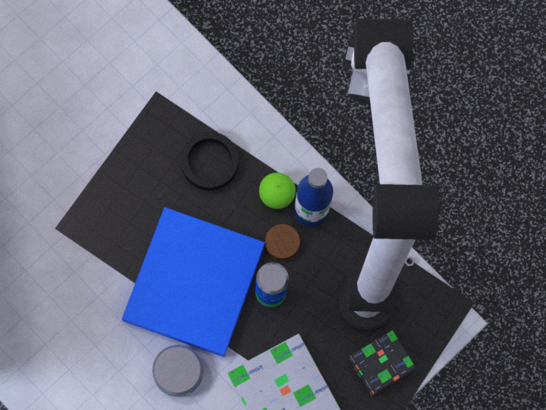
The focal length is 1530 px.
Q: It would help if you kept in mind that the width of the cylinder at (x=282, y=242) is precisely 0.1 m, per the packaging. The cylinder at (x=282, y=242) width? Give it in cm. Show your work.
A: True span = 10.0 cm (given)
Answer: 10.0 cm
